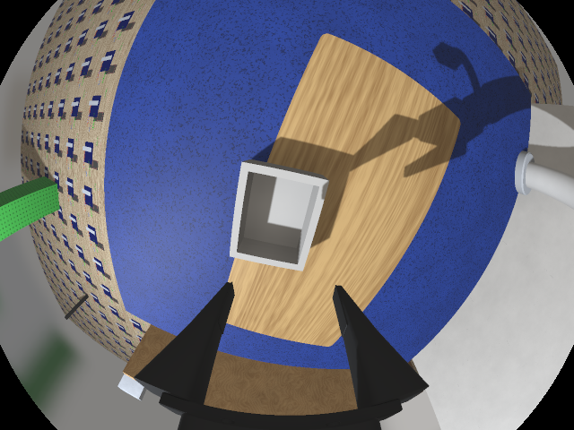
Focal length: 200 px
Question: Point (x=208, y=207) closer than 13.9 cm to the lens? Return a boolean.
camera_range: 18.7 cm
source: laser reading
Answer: false

